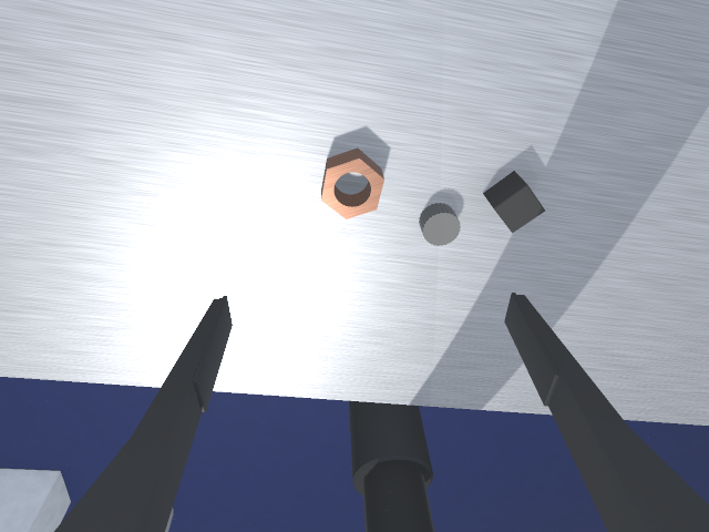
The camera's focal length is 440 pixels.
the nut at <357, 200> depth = 30.8 cm
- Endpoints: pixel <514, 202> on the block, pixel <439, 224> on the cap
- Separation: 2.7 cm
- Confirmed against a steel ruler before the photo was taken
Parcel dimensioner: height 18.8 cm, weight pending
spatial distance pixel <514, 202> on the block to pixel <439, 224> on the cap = 2.7 cm
